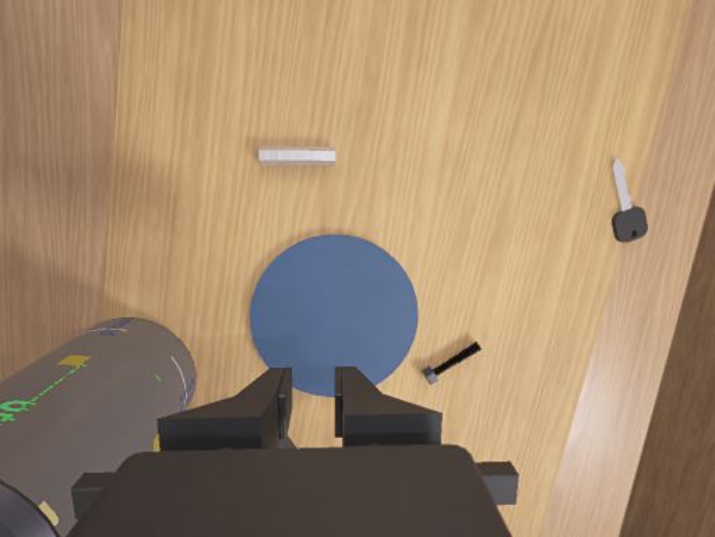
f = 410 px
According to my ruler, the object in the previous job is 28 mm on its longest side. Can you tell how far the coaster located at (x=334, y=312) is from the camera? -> 219 mm
